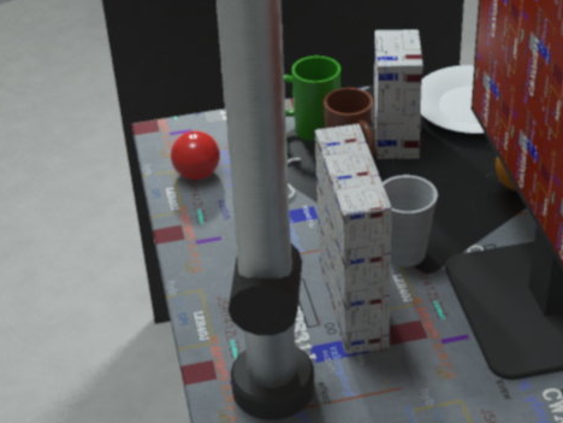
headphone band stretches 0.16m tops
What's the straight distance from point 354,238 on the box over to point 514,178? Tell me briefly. About 0.26m.
